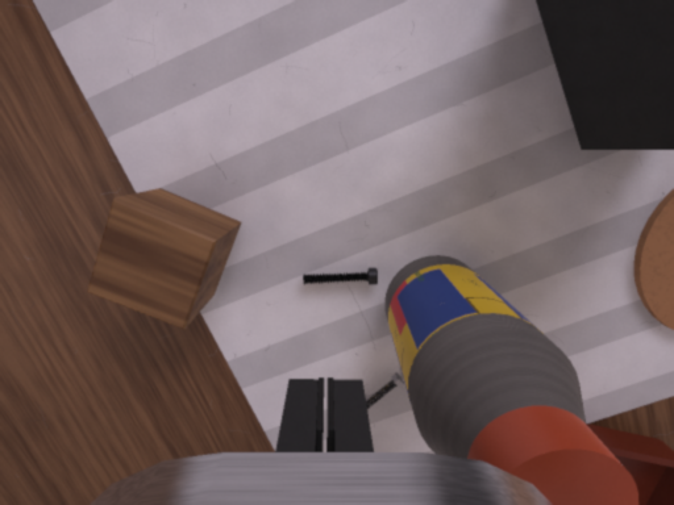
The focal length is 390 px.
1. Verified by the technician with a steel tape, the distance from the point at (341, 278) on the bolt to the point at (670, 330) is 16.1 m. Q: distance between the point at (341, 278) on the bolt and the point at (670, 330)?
That 16.1 m doesn't fit this picture. I'd estimate 16.1 centimetres.
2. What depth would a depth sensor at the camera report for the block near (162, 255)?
14 centimetres
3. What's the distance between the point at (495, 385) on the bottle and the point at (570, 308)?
11.7 centimetres
